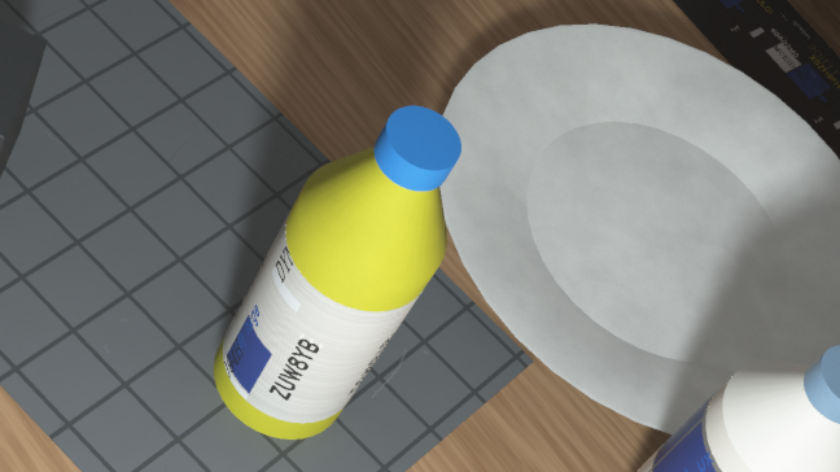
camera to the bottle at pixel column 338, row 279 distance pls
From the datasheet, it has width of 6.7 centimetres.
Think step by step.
Real size = 6.7 cm (from the question)
Edges: (281, 228), (407, 312)
Size in pixels = √((407 − 281)² + (312 − 228)²) = 151 px
Focal length ≈ 1770 px
Depth = focal length × real size ÷ size in pixels = 1770 × 6.7 ÷ 151 = 78.5 cm
